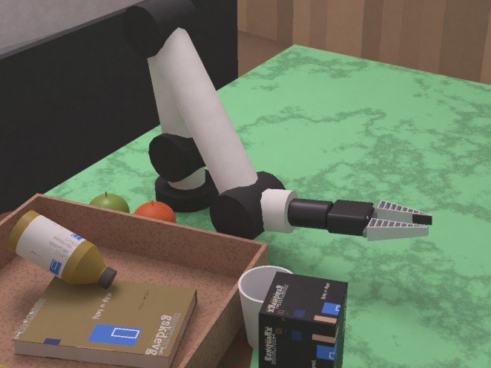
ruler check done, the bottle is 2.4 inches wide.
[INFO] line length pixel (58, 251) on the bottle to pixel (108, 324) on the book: 5 inches
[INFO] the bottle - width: 2.4 inches
